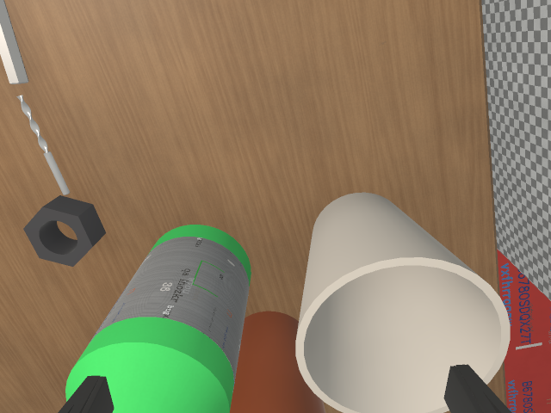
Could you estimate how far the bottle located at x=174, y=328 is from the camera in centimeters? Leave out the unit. 14.2
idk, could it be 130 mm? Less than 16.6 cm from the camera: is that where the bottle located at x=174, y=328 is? yes
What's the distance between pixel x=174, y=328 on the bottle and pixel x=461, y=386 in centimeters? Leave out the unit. 9.6
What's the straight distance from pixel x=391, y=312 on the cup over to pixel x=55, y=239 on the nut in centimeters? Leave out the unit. 18.7
